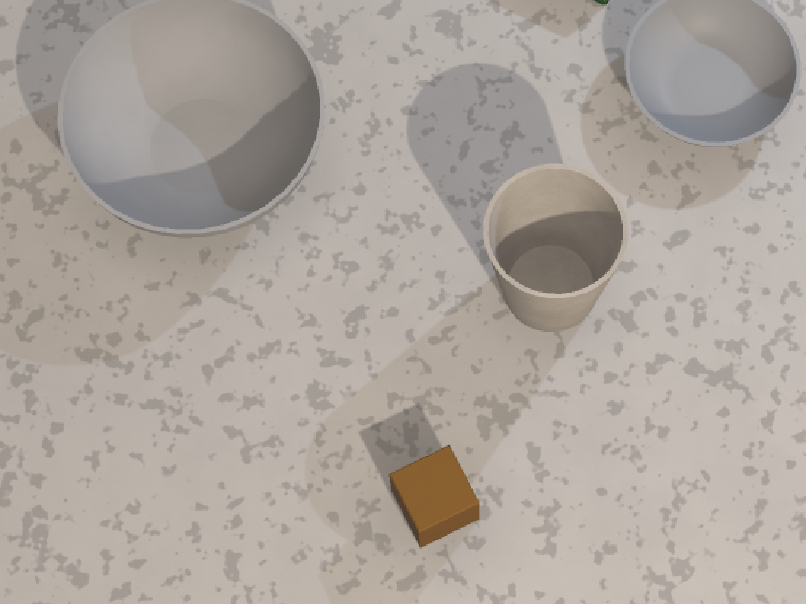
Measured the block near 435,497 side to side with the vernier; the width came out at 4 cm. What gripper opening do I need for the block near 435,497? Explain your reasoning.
Physical size ≈ 4.0 cm (as stated)
So the width is 4.0 cm.
